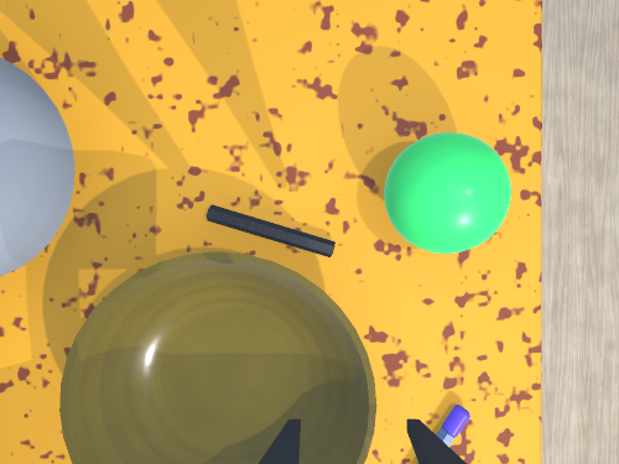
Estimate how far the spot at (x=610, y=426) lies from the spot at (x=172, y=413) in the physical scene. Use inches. 40.3
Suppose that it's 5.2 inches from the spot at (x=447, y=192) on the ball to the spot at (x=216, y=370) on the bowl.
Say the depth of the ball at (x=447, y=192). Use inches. 5.6
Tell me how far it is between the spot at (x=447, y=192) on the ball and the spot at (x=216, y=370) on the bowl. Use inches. 5.2
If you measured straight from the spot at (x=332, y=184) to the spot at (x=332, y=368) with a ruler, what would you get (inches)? 3.3
